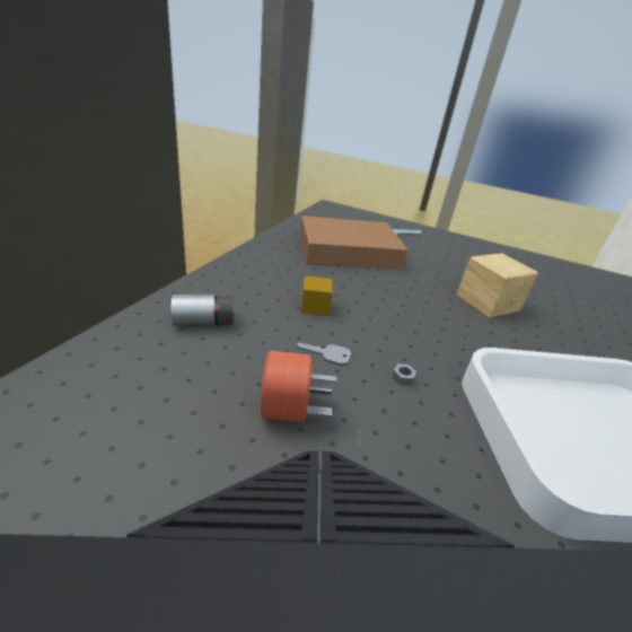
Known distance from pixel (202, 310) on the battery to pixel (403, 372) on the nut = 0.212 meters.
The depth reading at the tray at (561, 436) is 0.335 meters.
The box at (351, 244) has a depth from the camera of 0.565 meters.
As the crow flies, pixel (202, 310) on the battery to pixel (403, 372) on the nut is 0.212 meters.
